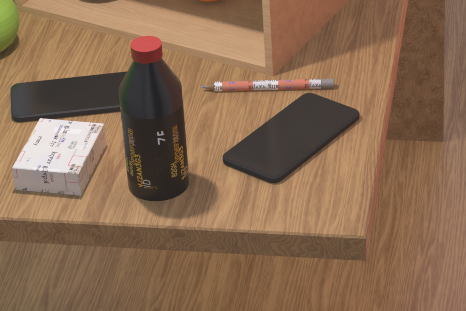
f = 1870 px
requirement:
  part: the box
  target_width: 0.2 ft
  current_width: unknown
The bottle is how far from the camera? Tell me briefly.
Close to 5.9 ft.
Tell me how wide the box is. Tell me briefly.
That'd be about 0.3 ft.
